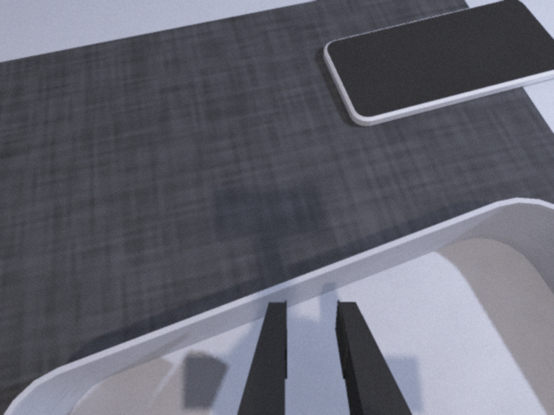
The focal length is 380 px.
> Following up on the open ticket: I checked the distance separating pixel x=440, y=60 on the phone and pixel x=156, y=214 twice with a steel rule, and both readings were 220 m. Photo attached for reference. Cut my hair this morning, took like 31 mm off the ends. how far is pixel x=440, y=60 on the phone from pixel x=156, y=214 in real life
Roughly 218 mm. The 220 m figure must have the wrong number or unit.
